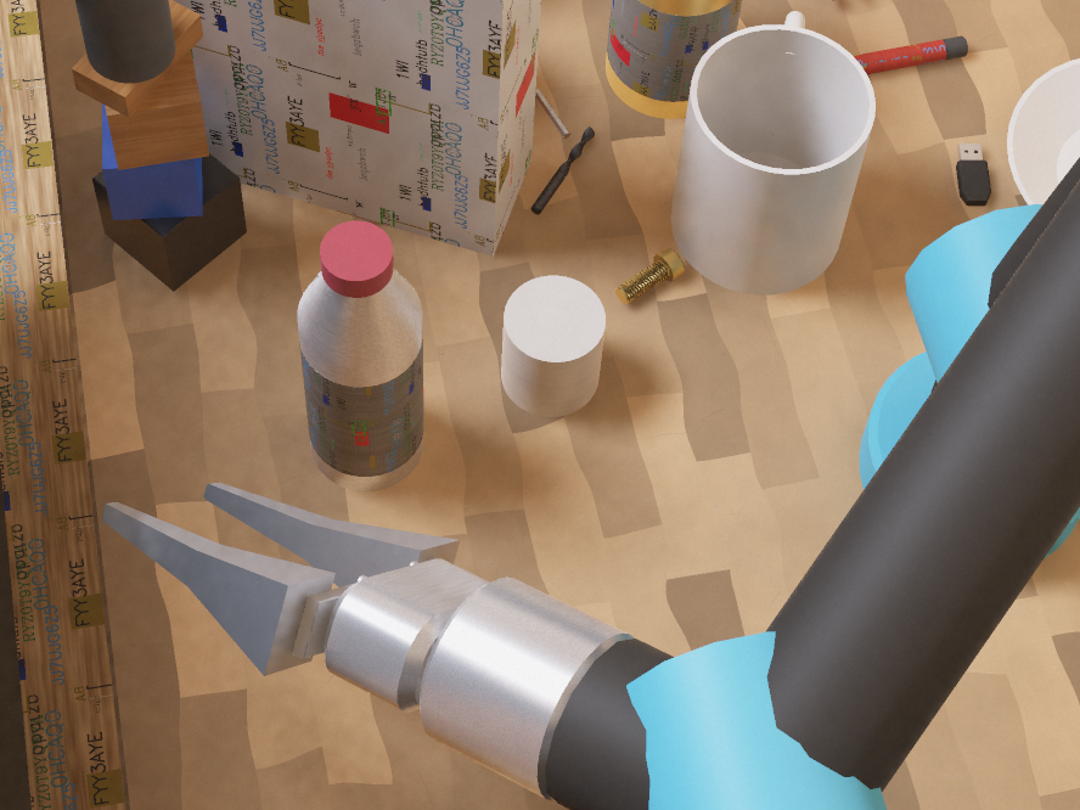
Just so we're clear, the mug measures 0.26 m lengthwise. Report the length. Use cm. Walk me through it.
Actual span = 26.0 cm (your figure)
There's nothing to calculate: the length is 26.0 cm.
